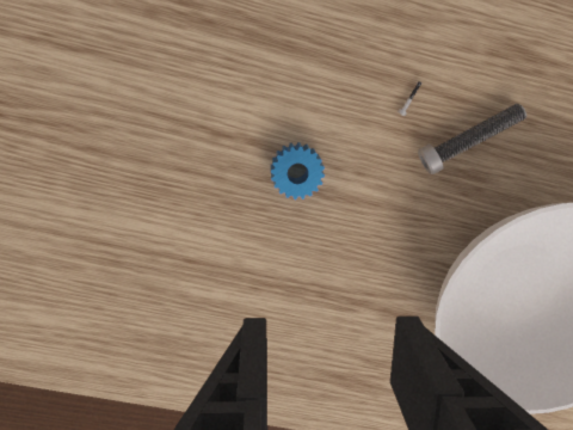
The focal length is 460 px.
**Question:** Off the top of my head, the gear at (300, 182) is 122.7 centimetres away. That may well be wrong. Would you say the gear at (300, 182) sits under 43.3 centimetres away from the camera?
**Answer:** Yes

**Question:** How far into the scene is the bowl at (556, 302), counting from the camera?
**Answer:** 34.2 centimetres

